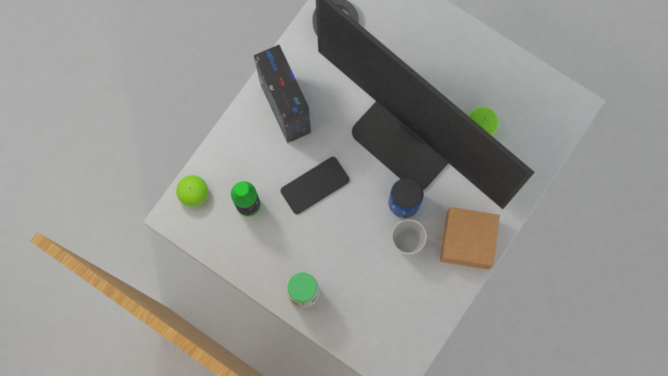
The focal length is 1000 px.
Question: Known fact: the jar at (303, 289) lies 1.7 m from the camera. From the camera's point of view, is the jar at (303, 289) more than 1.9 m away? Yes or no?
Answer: No.

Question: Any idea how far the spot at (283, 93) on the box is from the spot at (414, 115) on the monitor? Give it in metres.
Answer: 0.2 m.

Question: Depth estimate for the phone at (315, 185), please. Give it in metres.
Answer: 1.8 m.

